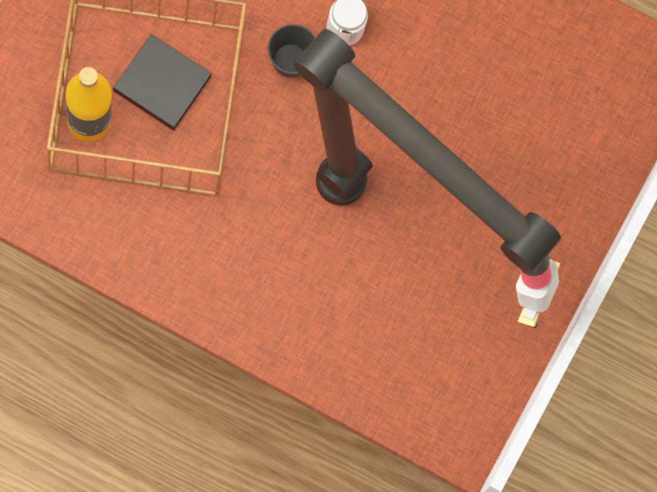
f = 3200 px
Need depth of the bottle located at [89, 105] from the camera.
5.29 m.
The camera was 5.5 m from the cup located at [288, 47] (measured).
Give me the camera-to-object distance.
5.5 m.
